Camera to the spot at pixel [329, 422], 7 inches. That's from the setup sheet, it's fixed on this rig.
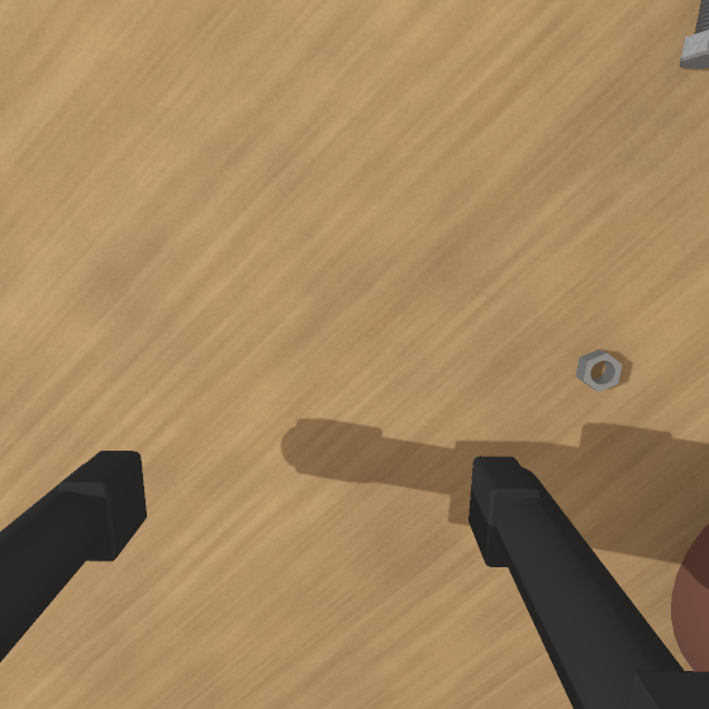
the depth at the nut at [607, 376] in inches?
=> 6.7 inches
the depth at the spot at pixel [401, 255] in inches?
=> 6.5 inches
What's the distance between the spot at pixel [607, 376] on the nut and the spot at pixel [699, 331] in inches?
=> 1.4 inches
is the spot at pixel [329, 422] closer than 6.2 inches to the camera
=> No
